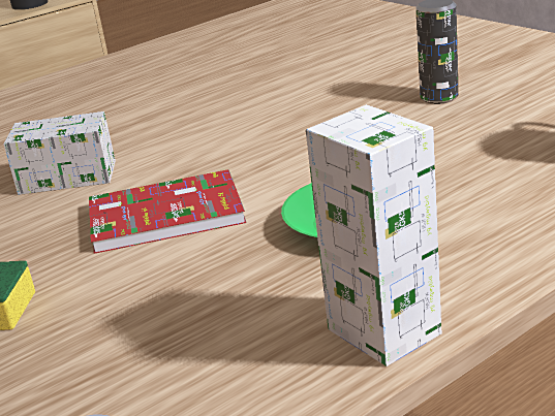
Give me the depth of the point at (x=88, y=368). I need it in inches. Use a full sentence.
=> The distance between the lens and the point at (x=88, y=368) is 32.3 inches.
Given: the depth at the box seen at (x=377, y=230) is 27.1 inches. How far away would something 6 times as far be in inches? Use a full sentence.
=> That would be 162.6 inches.
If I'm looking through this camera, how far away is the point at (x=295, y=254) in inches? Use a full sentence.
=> The z-distance from the camera to the point at (x=295, y=254) is 36.4 inches.
